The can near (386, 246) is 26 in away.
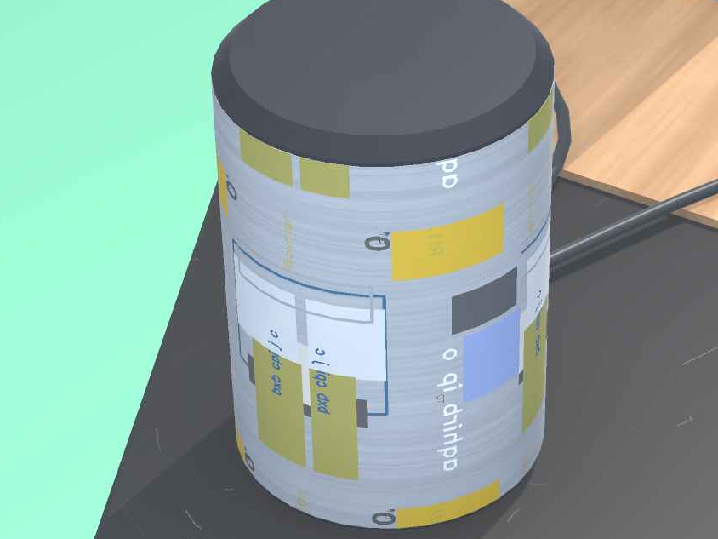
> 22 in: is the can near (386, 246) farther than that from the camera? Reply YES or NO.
YES
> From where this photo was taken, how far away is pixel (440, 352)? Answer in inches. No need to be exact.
27 in
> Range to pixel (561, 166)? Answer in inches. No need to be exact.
34 in
